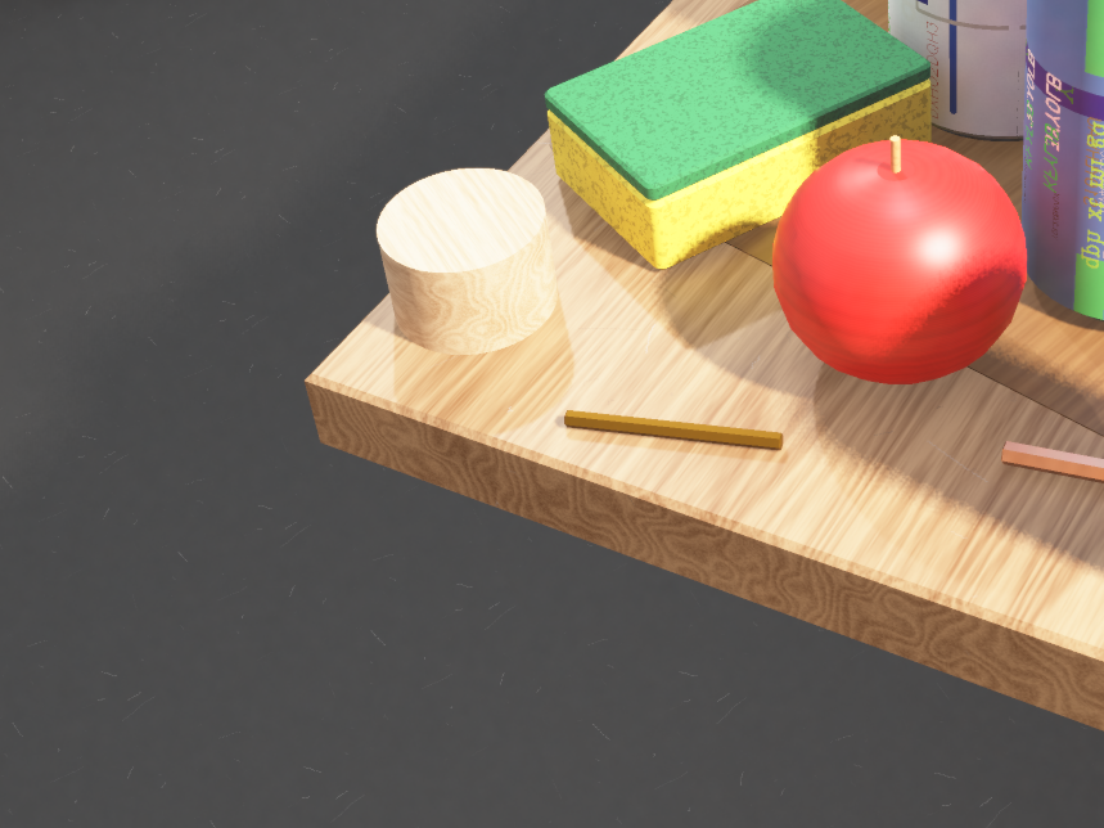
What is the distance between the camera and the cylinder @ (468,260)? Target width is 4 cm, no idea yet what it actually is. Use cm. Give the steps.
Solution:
Physical span ≈ 4.9 cm
Opposite edges: (387, 277), (551, 245)
Span in pixels = √((551 − 387)² + (277 − 245)²) = 167 px
Focal length ≈ 2110 px
Depth = focal length × physical span / span in pixels = 2110 × 4.9 / 167 = 61.9 cm
